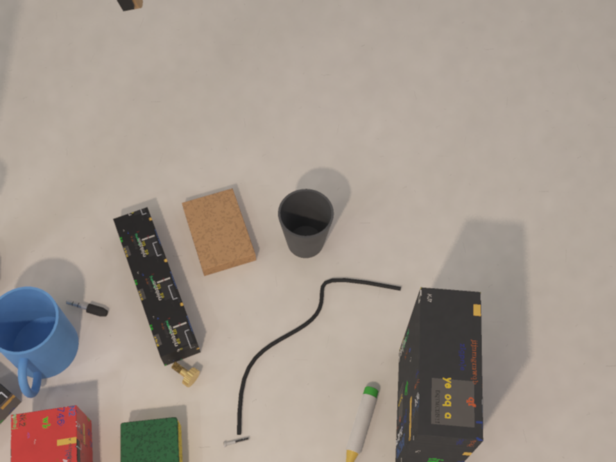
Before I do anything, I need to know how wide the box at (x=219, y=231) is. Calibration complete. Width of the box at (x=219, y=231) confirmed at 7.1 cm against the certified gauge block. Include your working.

Physical size ≈ 7.1 cm (given)
So the width is 7.1 cm.
